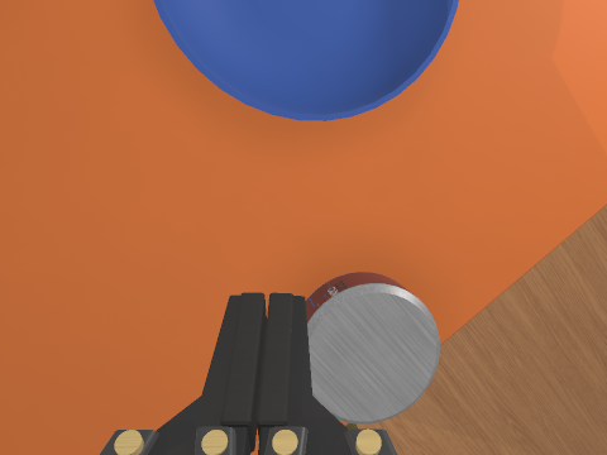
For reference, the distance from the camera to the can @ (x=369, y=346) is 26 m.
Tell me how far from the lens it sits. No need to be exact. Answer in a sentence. About 26cm, going by the photo. Is 26 m a typo?
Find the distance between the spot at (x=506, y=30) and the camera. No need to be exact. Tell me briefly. 28cm or so.
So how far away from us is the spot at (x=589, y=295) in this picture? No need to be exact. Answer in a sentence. The camera is 122cm from the spot at (x=589, y=295).
